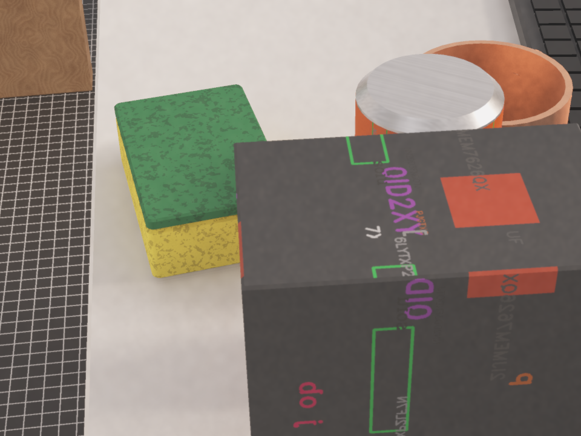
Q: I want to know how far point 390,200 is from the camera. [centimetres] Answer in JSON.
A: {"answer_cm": 29.4}
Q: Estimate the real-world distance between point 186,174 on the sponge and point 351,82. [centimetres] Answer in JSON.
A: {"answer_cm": 16.9}
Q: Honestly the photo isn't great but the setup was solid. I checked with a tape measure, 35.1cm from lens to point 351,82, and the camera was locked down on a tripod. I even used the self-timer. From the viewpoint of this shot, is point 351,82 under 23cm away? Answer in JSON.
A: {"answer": false}
